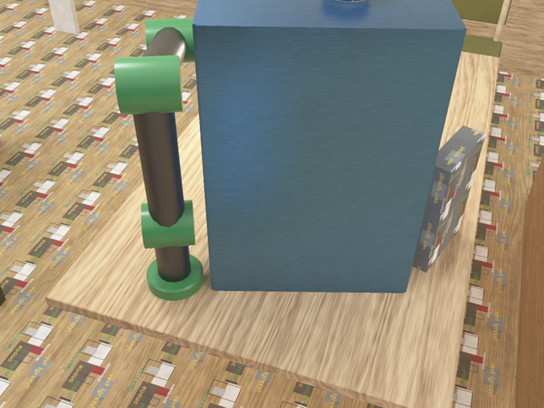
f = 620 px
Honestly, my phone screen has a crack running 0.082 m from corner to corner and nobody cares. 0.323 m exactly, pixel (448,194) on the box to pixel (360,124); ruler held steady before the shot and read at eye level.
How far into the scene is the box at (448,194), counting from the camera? 1.323 m
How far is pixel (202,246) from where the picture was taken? 1.521 m
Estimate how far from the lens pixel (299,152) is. 1.161 m
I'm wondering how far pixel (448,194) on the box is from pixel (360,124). 0.323 m
